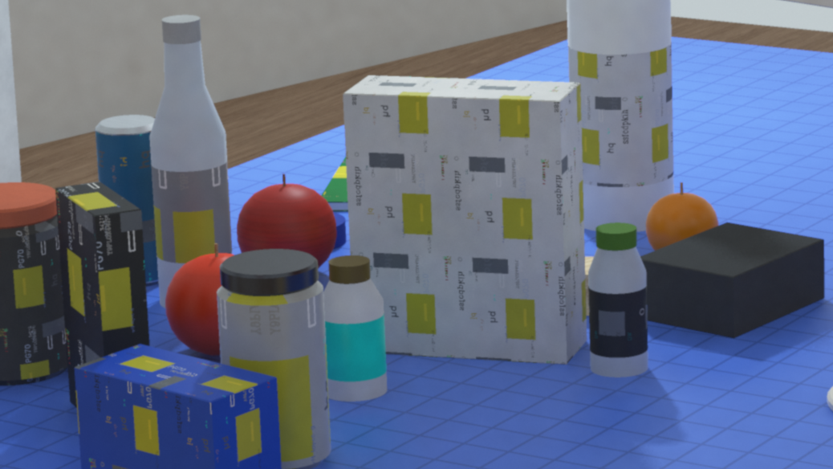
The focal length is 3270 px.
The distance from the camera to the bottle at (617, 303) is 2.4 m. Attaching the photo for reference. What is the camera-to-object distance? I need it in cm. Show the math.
Depth ≈ 240.0 cm (given)
So the depth is 240.0 cm.
